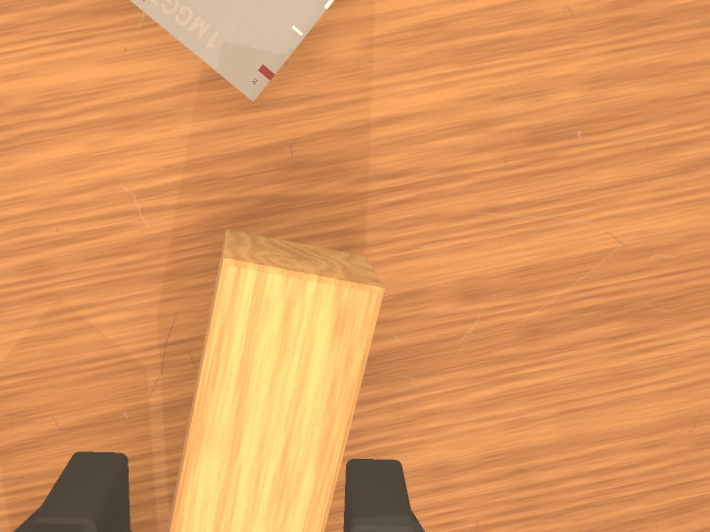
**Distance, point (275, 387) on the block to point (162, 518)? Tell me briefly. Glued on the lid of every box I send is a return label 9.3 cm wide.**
Straight-line distance, point (275, 387) on the block to point (162, 518): 7.7 cm.

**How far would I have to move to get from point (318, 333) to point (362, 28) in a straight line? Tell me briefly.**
Point (318, 333) and point (362, 28) are 8.5 cm apart.

